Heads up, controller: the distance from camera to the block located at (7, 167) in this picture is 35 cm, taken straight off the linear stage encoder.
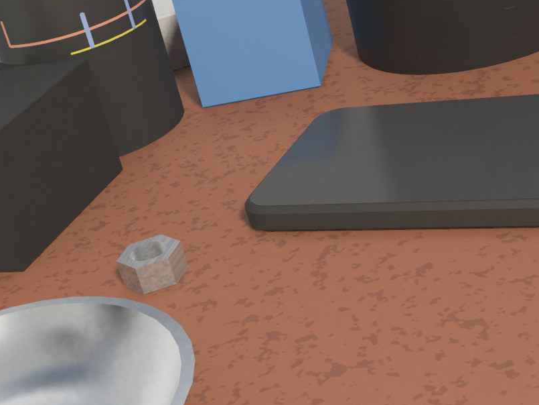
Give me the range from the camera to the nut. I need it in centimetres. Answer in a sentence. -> Along the camera's viewing axis, the nut is 32 cm out.
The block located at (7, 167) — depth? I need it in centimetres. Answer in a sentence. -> The depth at the block located at (7, 167) is 35 cm.
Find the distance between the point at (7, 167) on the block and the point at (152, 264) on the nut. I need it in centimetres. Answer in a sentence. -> The straight-line distance between the point at (7, 167) on the block and the point at (152, 264) on the nut is 6 cm.
